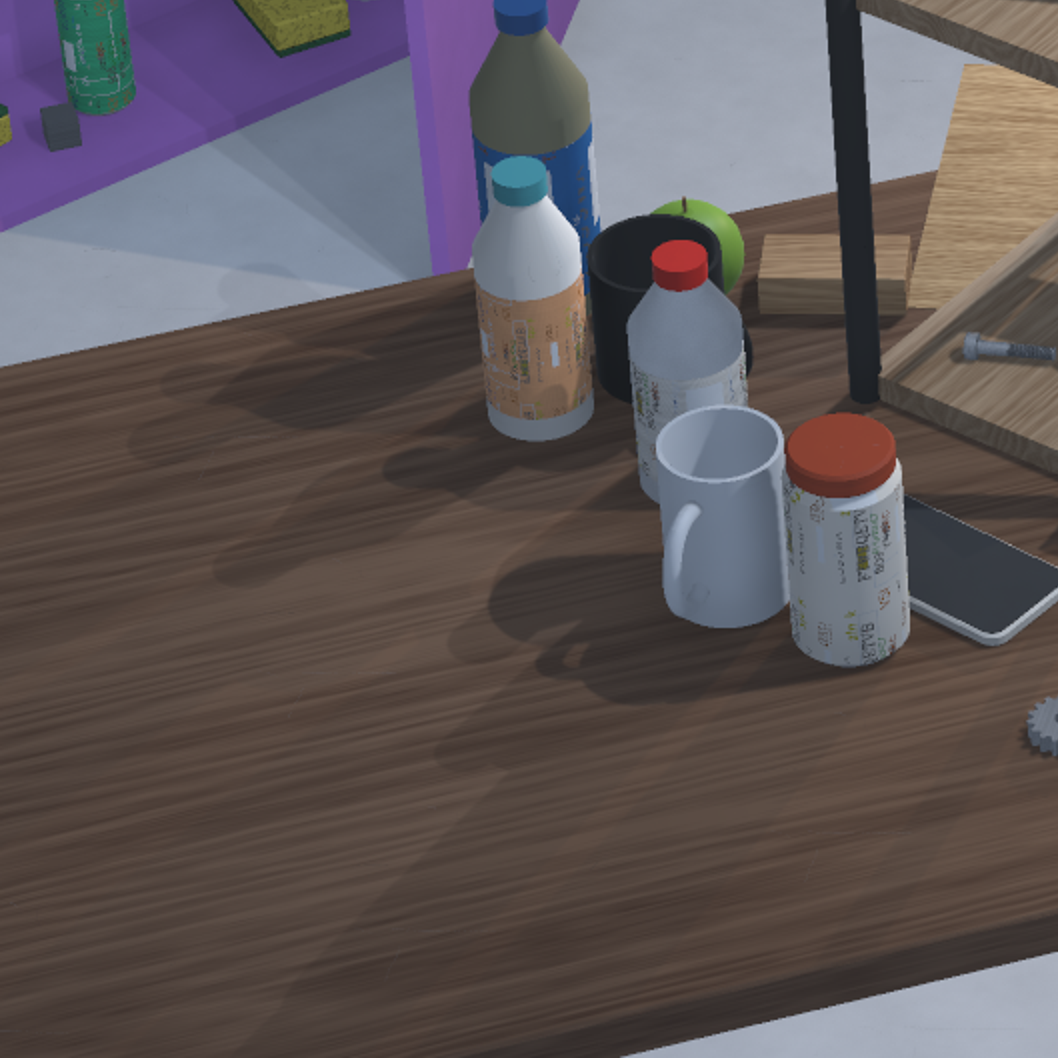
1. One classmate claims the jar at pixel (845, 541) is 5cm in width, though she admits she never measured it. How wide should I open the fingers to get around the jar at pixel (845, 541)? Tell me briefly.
Width-wise, the jar at pixel (845, 541) comes in at 6cm.
